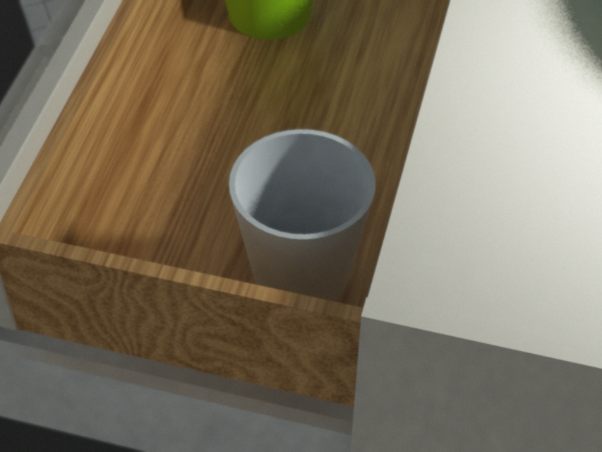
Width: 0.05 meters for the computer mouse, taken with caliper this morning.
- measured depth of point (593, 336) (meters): 0.501
